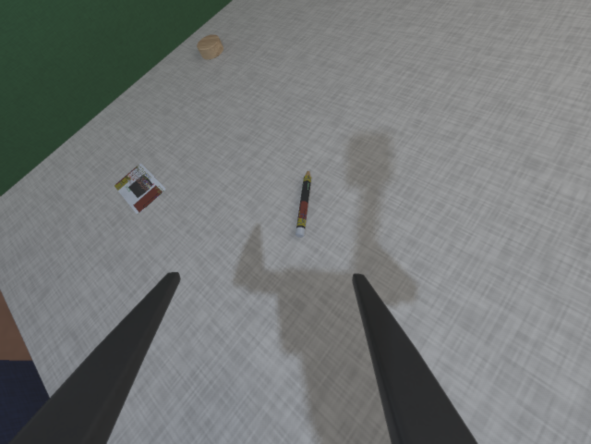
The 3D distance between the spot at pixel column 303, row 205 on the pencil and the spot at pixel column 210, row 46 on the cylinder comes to 40.4 centimeters.
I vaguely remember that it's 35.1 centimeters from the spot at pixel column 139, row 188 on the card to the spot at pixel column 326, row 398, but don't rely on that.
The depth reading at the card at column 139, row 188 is 42.2 centimeters.
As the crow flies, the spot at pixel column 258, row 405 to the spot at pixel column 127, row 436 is 13.5 centimeters.
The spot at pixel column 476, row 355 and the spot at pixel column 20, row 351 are 184.5 centimeters apart.
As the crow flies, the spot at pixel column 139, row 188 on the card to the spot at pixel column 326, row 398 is 37.9 centimeters.
